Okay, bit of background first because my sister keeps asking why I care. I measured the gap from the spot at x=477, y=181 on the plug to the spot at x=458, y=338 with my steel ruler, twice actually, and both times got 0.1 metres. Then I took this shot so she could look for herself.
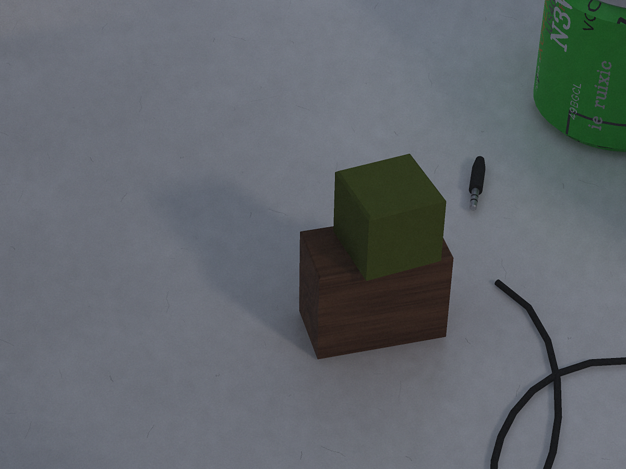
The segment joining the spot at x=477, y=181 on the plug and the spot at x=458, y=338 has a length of 0.1 metres.
